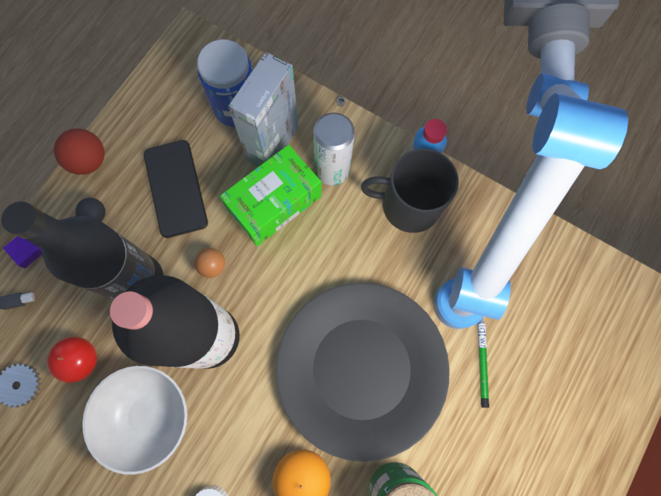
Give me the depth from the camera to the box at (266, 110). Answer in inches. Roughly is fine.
25 in
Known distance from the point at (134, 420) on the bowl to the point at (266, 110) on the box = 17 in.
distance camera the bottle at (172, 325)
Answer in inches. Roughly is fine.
18 in
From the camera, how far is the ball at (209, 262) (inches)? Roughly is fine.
27 in
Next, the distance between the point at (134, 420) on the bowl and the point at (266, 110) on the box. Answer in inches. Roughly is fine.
17 in
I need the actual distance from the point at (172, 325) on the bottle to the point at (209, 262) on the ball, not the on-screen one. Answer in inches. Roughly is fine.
9 in
